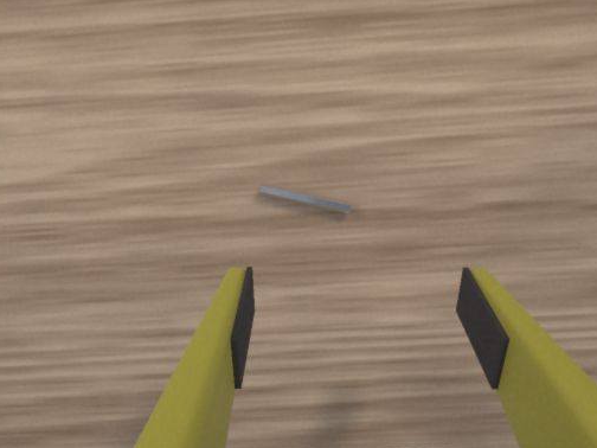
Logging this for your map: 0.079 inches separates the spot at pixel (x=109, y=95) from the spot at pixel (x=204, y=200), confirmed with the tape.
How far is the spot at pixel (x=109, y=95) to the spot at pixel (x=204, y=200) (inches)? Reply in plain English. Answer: About 2.3 inches, going by the photo. Is 0.079 inches a typo?
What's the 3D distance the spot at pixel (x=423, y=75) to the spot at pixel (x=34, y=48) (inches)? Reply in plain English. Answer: I get 6.3 inches.
